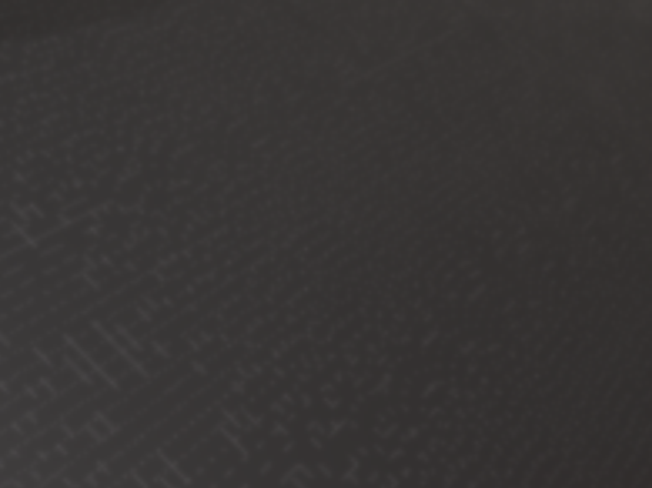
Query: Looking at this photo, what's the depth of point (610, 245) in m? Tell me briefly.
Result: Close to 2.67 m.
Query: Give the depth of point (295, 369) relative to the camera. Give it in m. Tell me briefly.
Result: Roughly 1.74 m.
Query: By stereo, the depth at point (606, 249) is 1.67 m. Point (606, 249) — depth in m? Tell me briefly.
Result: That's given as 1.67 m.
